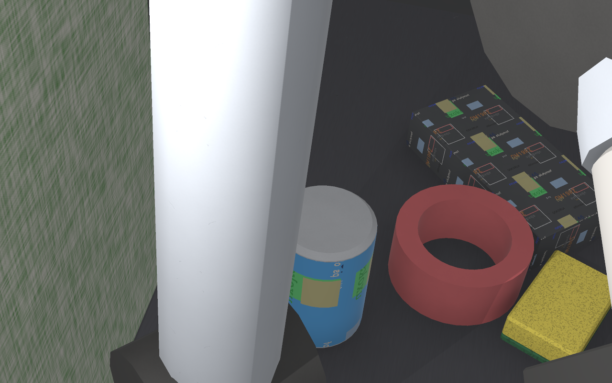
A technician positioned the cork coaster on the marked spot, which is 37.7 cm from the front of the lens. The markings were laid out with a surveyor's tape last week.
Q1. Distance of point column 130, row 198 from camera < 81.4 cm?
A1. No

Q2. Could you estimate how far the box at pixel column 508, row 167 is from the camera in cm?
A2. 83

